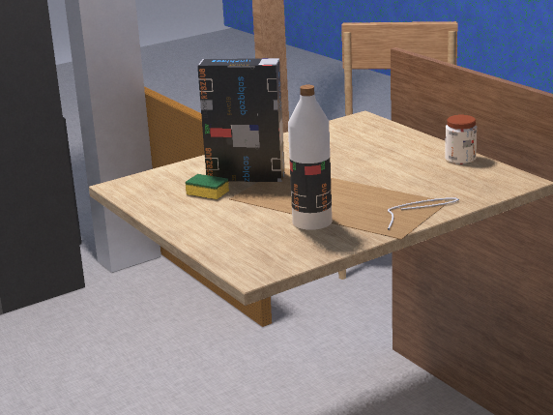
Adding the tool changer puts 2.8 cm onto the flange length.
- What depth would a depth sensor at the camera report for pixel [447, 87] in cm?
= 291
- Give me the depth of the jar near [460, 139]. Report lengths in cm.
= 263
